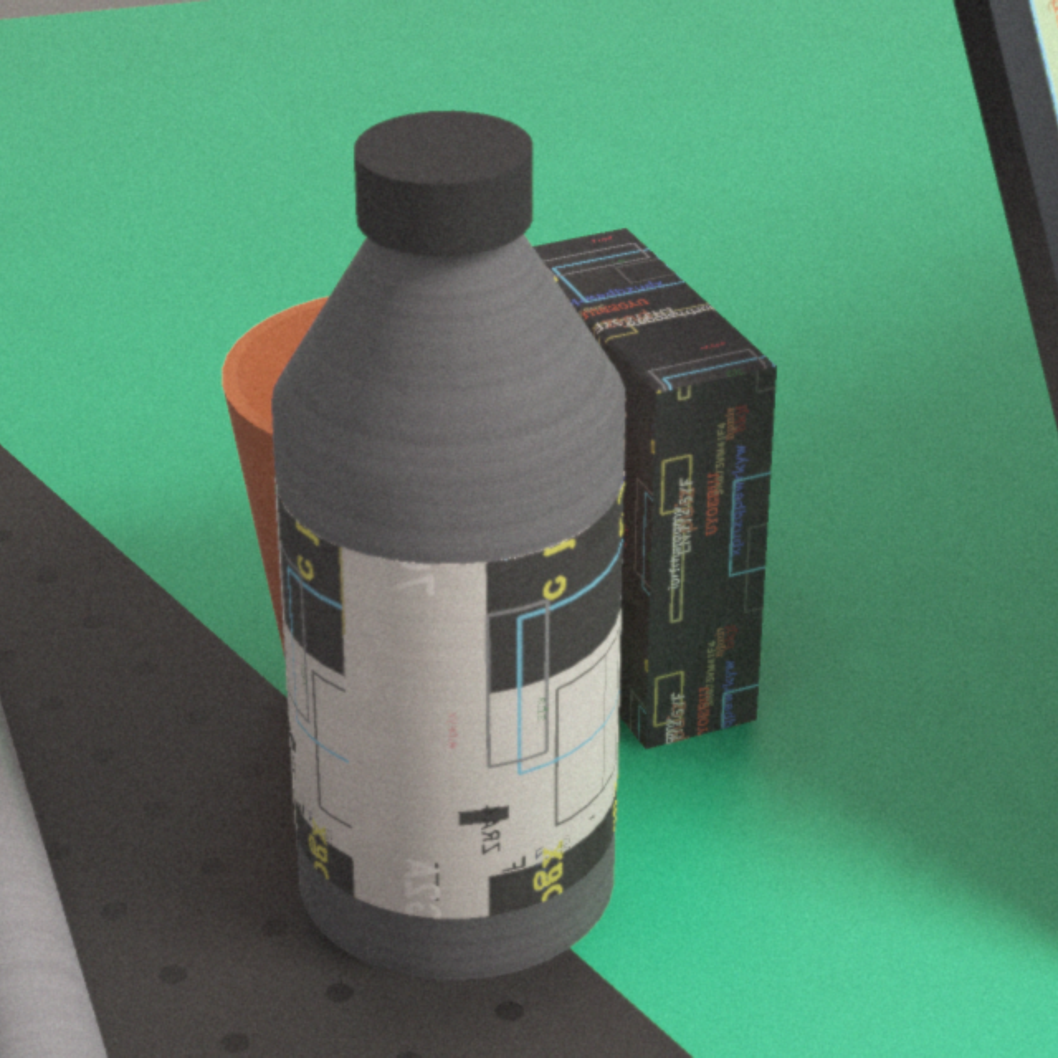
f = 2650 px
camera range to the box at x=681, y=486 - 20.7 inches.
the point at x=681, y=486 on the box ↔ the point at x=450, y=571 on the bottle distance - 3.7 inches.
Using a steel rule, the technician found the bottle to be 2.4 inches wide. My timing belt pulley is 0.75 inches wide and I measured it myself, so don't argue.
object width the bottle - 2.4 inches.
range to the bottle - 17.8 inches.
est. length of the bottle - 6.4 inches.
